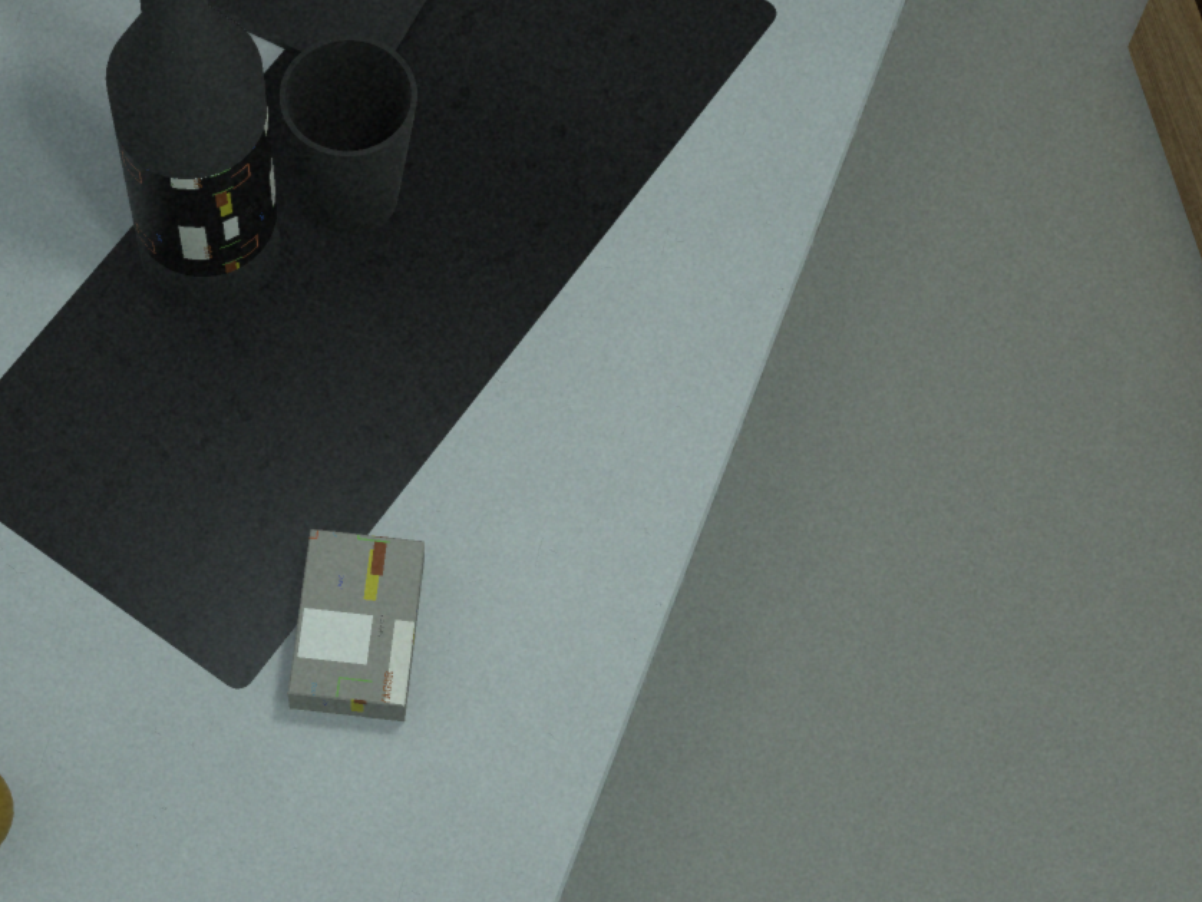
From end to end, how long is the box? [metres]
0.09 m
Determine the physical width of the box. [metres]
0.06 m
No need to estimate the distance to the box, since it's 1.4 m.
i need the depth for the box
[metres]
1.4 m
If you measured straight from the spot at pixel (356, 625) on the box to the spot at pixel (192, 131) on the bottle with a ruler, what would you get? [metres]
0.25 m
